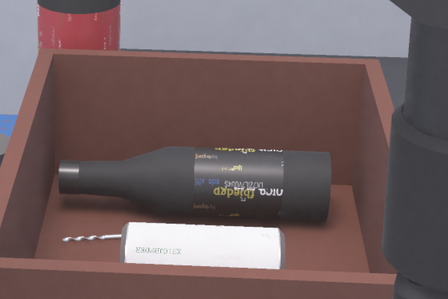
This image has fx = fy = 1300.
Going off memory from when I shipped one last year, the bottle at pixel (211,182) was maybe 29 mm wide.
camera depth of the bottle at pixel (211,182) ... 1100 mm
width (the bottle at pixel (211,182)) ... 59 mm
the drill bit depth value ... 1098 mm
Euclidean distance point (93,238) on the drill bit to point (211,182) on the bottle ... 110 mm
